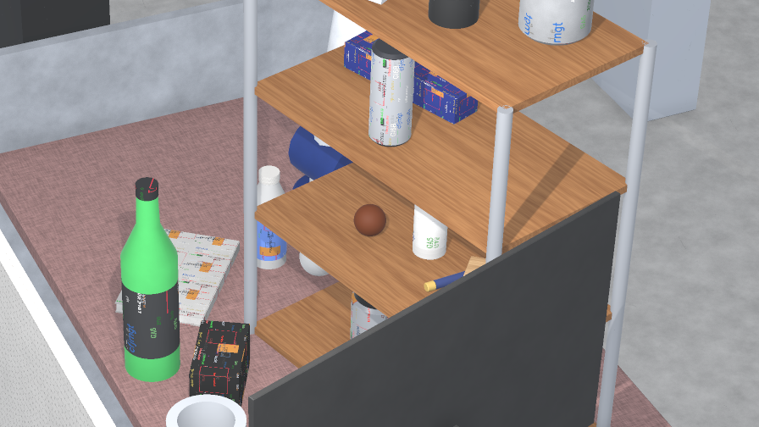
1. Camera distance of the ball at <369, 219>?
3.1 m
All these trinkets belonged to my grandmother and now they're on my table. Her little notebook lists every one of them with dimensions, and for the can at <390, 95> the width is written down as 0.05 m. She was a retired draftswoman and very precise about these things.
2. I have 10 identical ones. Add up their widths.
0.5 m
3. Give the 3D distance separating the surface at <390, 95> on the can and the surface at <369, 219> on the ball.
0.24 m
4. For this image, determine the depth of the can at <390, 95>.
2.79 m
